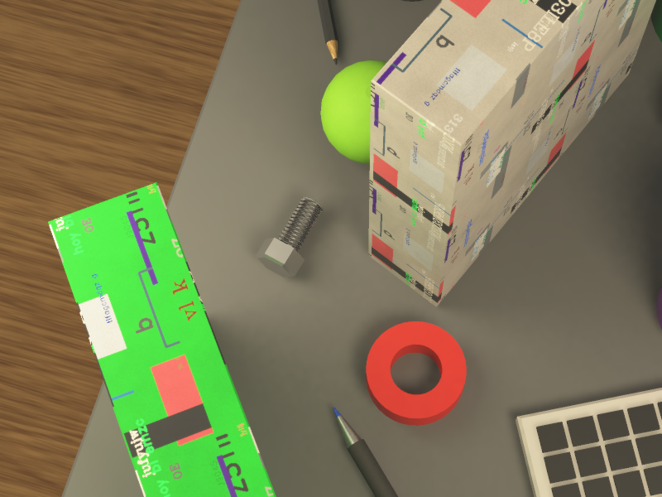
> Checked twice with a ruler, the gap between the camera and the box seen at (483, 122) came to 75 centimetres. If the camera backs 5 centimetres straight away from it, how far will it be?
80 centimetres
